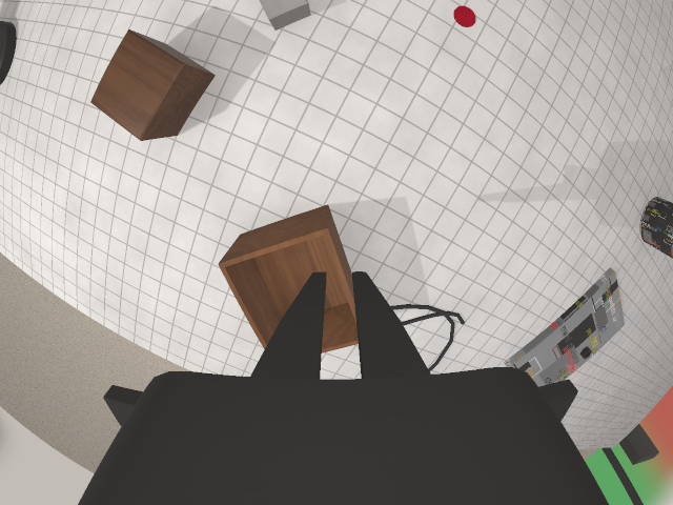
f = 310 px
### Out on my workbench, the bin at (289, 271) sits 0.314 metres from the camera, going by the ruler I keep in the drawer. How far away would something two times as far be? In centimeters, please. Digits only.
62.8

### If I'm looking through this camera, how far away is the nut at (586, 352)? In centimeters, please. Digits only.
36.4

